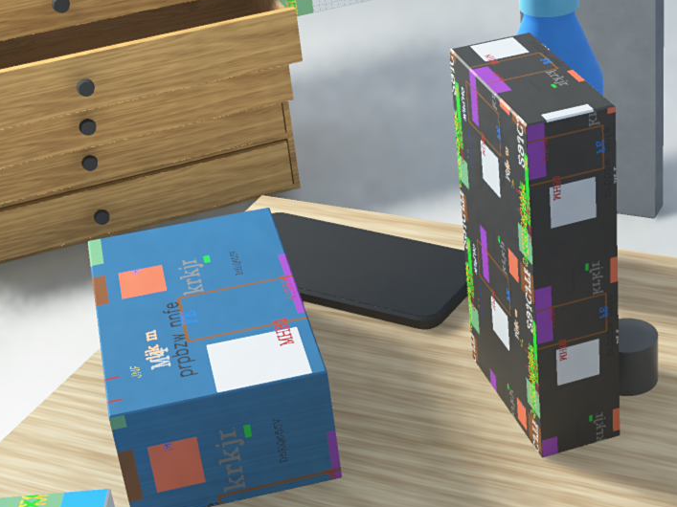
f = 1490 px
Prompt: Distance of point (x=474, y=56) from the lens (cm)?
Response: 66.4 centimetres

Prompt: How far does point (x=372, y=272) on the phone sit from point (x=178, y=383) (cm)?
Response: 19.6 centimetres

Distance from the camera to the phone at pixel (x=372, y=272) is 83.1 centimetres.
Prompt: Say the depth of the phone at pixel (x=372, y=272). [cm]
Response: 83.1 centimetres

